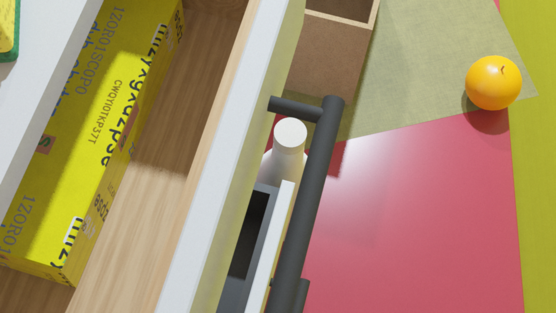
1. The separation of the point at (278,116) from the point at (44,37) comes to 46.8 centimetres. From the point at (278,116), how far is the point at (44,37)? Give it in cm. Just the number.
46.8
